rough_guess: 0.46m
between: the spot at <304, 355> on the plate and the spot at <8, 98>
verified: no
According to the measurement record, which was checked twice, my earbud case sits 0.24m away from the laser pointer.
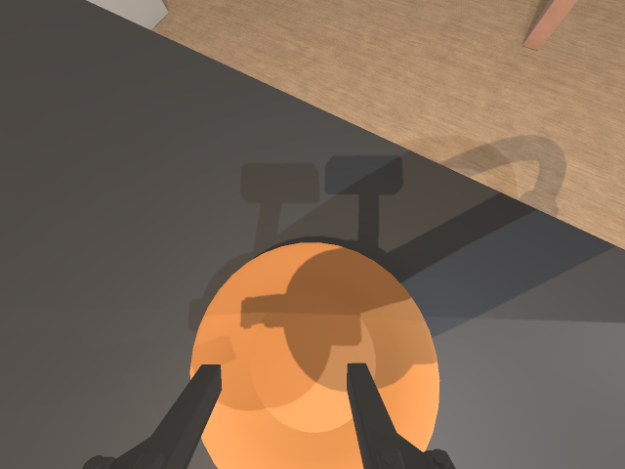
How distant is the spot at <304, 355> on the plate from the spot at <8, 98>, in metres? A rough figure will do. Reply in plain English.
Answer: I get 0.44m.
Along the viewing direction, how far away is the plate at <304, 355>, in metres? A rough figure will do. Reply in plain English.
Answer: About 0.17m.
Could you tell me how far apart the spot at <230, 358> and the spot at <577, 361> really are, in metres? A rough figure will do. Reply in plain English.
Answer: I'd say 0.23m.
